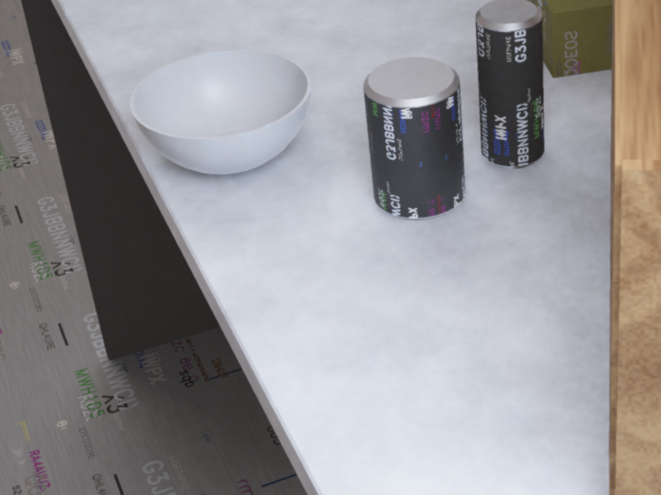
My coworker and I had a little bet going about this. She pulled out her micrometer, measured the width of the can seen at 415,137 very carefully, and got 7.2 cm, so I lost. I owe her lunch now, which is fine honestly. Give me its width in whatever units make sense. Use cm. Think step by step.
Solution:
True size ≈ 7.2 cm (your figure)
So the width is 7.2 cm.
